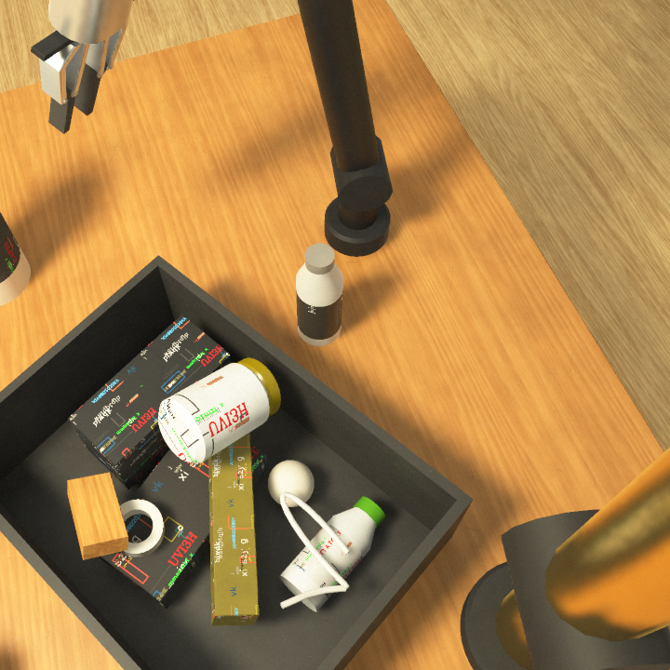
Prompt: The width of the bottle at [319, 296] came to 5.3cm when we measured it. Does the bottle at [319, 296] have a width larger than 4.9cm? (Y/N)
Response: Y

